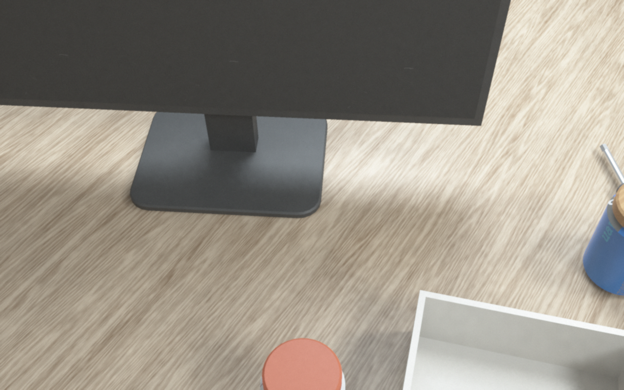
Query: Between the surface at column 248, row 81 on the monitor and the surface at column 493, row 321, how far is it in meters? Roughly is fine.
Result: 0.35 meters.
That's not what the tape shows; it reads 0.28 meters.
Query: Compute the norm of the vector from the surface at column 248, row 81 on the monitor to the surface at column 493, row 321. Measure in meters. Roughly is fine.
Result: 0.28 meters.
